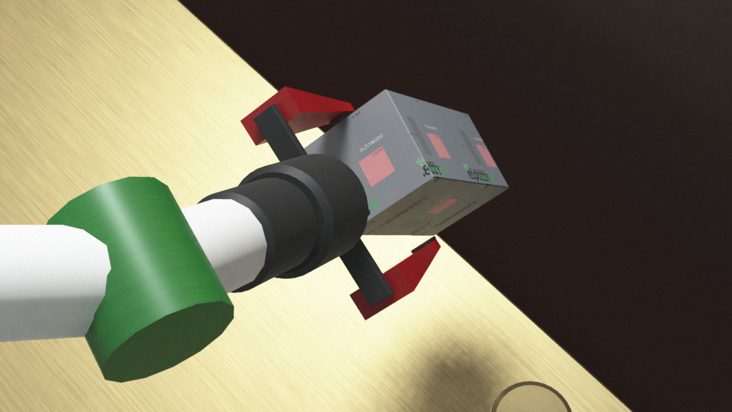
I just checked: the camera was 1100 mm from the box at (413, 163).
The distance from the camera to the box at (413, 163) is 1100 mm.
